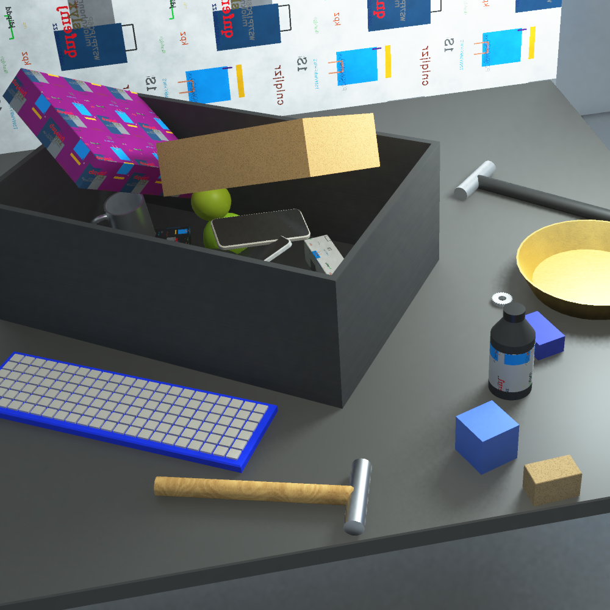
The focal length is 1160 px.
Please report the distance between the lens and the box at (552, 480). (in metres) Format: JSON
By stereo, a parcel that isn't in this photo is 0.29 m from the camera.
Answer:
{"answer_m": 1.44}
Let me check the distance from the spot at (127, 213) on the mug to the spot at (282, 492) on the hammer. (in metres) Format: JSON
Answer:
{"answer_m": 0.63}
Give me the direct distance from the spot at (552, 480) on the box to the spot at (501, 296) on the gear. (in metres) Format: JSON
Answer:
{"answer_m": 0.44}
